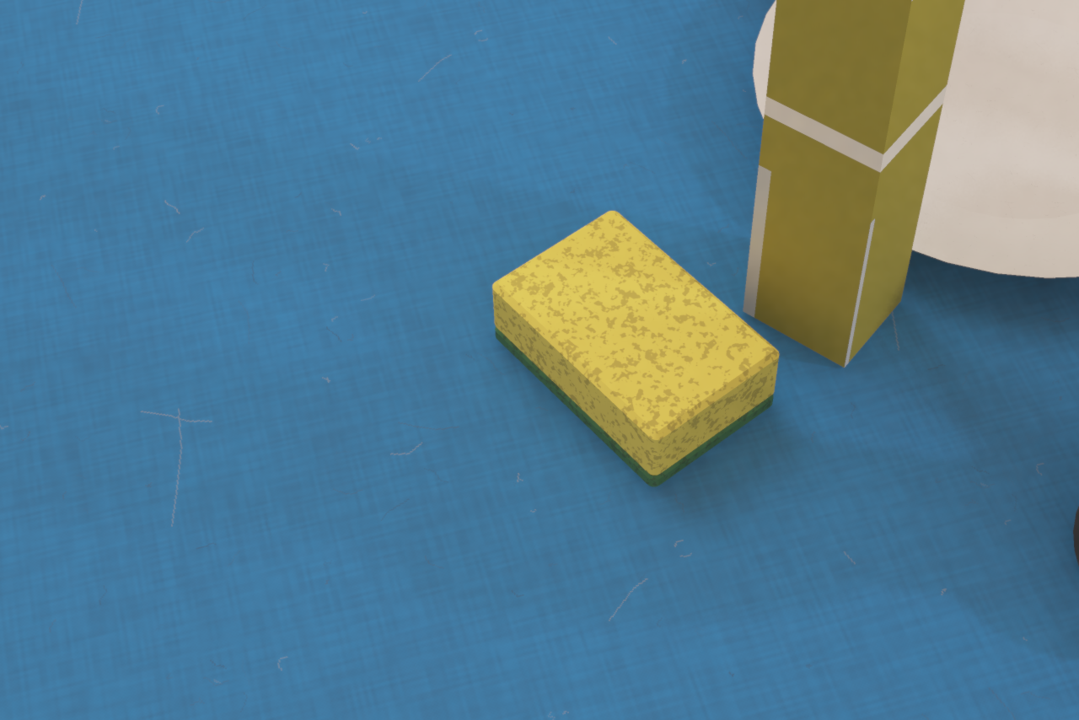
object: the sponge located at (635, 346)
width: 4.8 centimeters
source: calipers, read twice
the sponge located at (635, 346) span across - 4.8 centimeters
